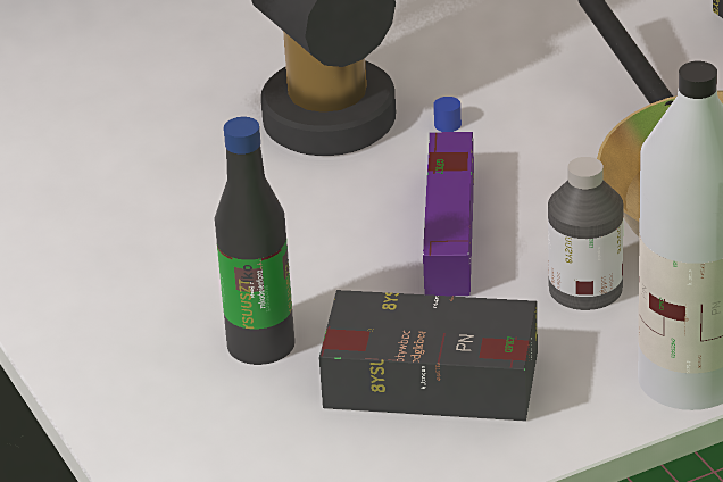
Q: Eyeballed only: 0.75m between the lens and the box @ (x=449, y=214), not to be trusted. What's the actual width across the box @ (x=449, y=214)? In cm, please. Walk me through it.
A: Depth ≈ 260.8 cm
Opposite edges: (425, 212), (472, 214)
Span in the image = √((472 − 425)² + (214 − 212)²) = 47 px
Focal length ≈ 2910 px
True span = depth × span in the image / focal length = 260.8 × 47 / 2910 = 4.2 cm
